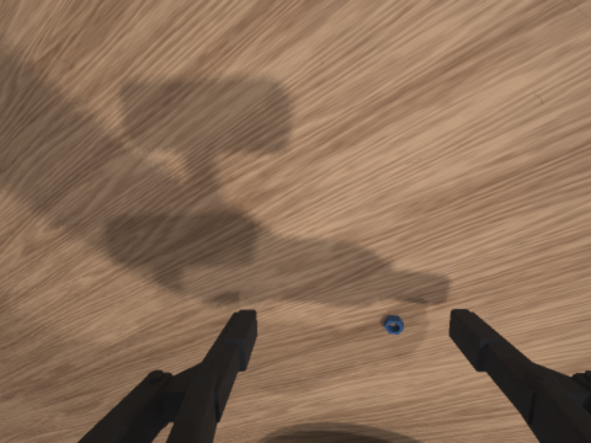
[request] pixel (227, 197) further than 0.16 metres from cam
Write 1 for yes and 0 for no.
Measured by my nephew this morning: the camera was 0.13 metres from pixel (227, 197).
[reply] 0
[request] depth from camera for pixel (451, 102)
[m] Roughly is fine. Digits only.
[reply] 0.09
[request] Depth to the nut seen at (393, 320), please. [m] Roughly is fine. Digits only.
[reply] 0.13
